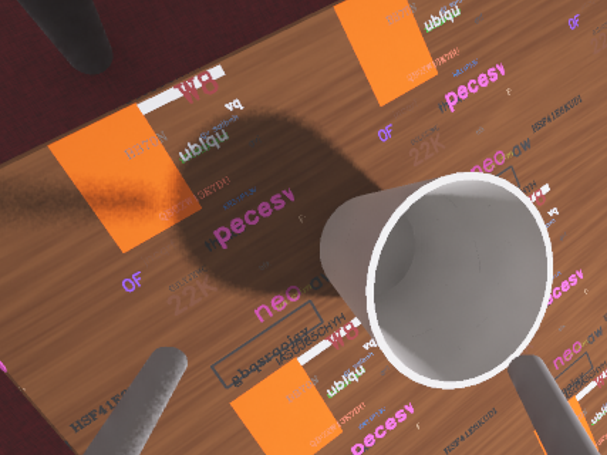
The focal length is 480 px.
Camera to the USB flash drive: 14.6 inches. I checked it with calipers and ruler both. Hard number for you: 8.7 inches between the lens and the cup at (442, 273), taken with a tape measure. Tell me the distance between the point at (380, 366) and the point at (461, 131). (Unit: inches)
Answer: 5.1
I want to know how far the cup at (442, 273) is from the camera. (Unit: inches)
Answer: 8.7
